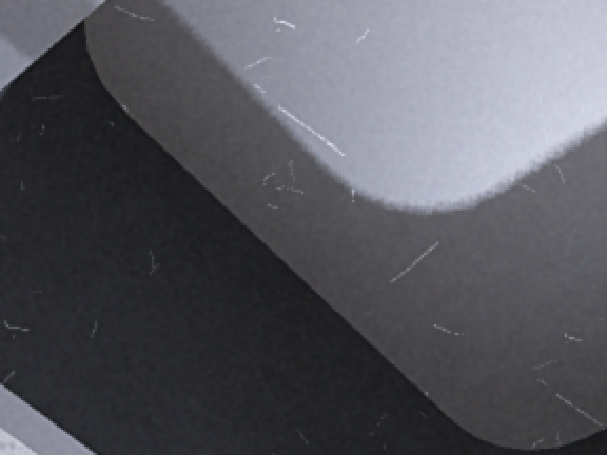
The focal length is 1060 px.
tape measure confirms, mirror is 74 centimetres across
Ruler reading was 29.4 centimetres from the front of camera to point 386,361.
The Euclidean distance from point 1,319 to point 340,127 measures 8.9 centimetres.
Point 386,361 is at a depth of 29.4 centimetres.
